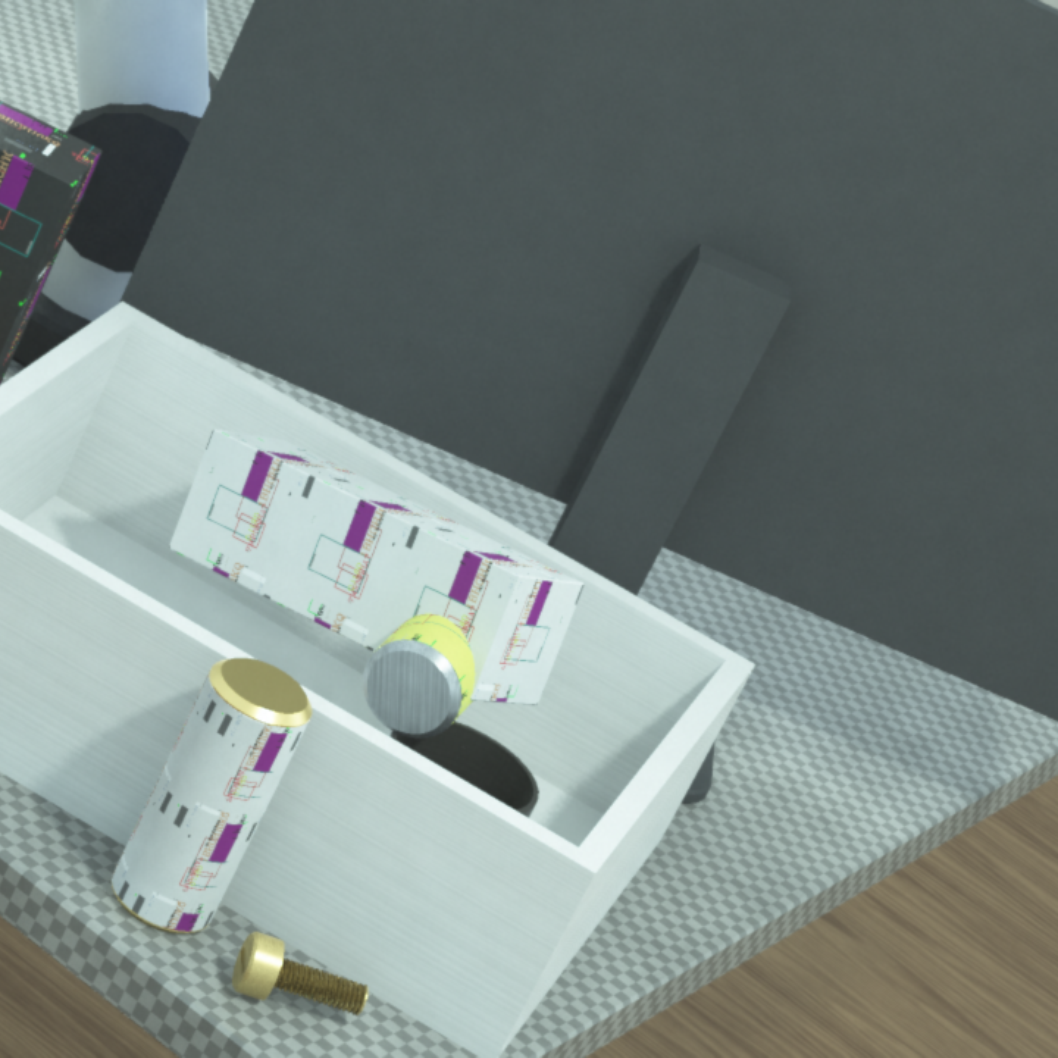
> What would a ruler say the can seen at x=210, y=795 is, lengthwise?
14 cm
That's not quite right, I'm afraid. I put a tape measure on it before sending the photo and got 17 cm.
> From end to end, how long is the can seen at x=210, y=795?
17 cm
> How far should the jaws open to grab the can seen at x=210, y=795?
6 cm
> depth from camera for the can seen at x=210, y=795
262 cm
